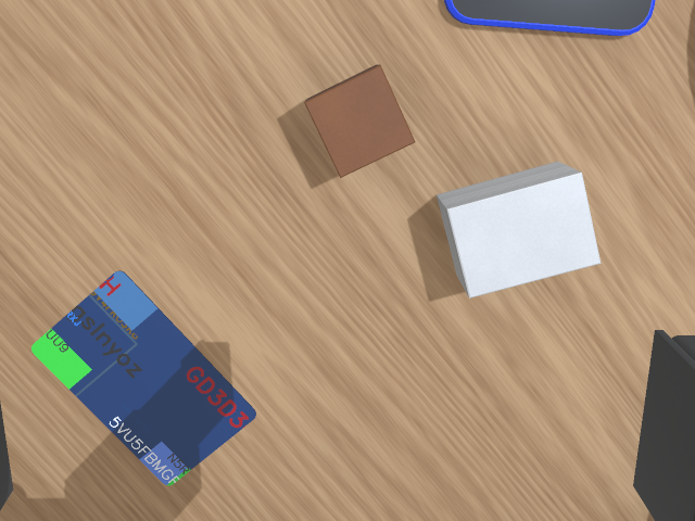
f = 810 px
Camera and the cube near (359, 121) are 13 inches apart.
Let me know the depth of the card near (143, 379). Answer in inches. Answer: 15.4
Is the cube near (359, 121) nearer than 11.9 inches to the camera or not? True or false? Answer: false
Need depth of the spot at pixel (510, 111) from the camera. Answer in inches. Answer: 14.3
